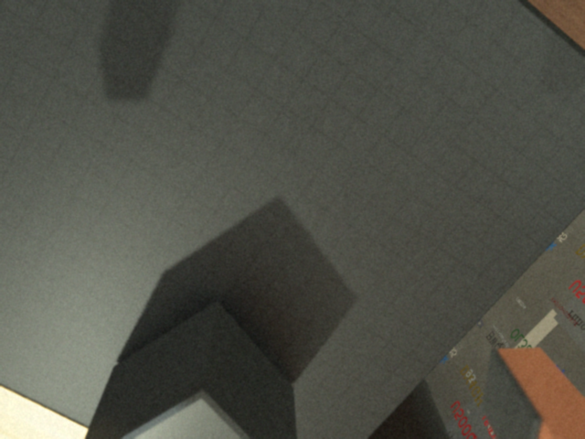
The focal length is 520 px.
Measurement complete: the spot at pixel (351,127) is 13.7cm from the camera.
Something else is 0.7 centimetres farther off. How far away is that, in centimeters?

That would be 14.4 centimetres.

